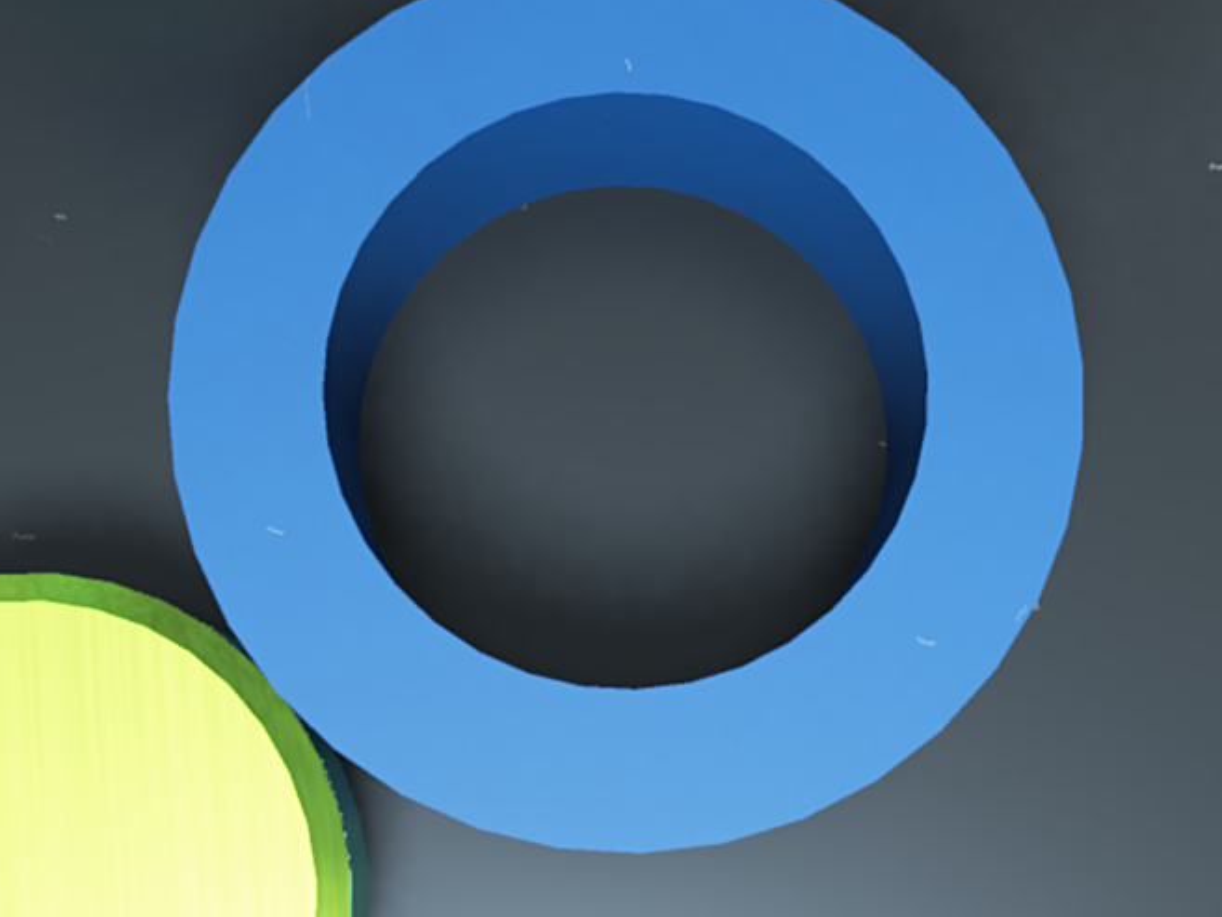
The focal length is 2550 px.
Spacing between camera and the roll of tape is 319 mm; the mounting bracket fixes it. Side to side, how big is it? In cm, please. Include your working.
Distance from the camera = 31.9 cm (given)
Edges: (306, 80), (948, 722)
Apparent size = sqrt((948 - 306)**2 + (722 - 80)**2) = 908 px
Actual size = distance from the camera * apparent size / focal length = 31.9 * 908 / 2550 = 11.4 cm
